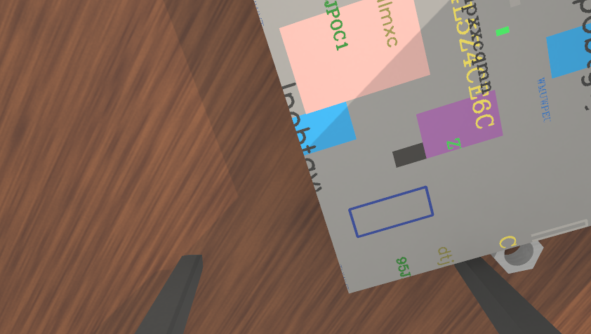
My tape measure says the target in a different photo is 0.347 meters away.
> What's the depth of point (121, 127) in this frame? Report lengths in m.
around 0.12 meters
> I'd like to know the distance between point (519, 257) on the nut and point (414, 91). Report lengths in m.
around 0.071 meters
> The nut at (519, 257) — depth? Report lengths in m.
around 0.129 meters
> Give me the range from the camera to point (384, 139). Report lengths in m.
around 0.098 meters
